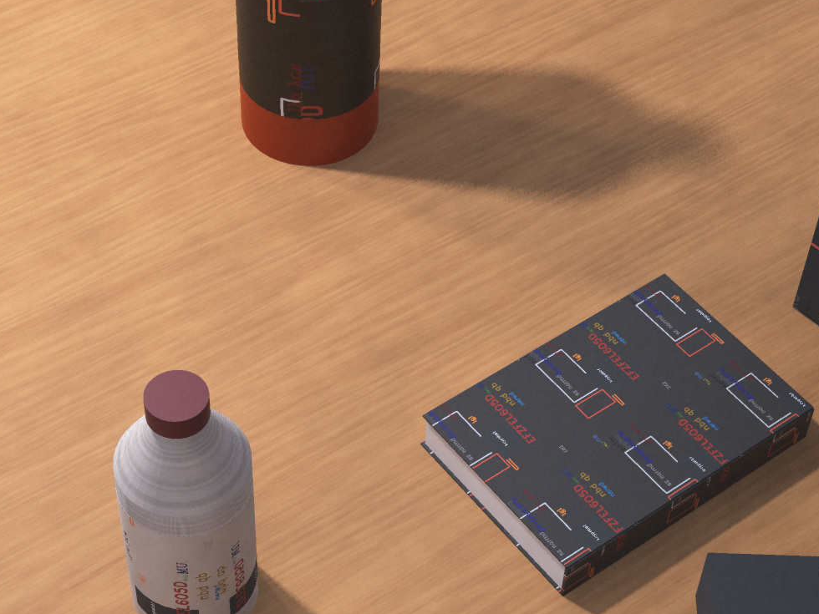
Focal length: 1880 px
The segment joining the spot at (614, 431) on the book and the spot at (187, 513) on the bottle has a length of 26.4 cm.
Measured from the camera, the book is 101.8 cm away.
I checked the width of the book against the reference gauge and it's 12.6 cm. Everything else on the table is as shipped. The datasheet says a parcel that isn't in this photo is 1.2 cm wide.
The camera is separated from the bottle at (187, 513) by 86.9 cm.
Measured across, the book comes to 12.6 cm.
